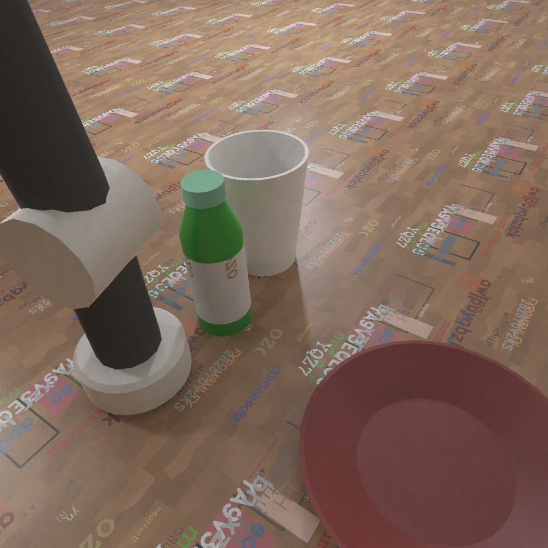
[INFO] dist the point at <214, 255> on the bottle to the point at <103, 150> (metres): 0.409
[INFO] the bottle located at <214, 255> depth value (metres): 0.339
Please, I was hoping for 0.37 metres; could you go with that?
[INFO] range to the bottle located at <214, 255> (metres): 0.339
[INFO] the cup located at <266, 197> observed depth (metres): 0.38
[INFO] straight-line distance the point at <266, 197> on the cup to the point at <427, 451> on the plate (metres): 0.218
